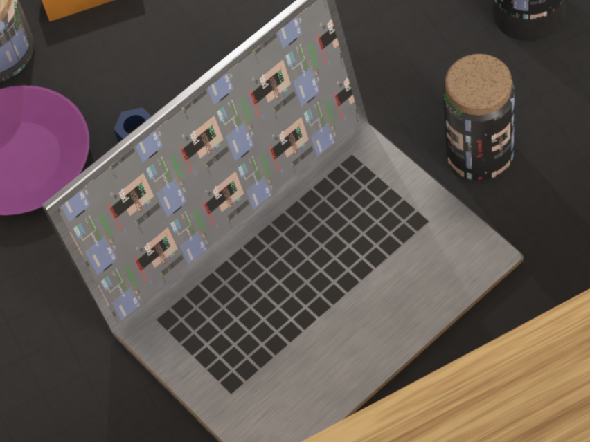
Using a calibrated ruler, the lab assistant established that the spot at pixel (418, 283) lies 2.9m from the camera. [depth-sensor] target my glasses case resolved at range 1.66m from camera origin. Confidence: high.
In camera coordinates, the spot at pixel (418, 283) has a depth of 2.9m.
